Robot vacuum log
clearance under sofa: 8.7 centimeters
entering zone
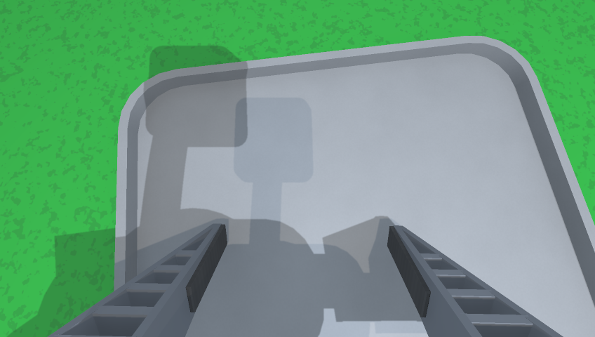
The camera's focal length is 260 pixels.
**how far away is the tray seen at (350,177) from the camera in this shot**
That's 14.1 centimeters.

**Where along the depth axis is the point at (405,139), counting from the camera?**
The depth is 14.7 centimeters.

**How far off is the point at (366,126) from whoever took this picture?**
Approximately 14.8 centimeters.

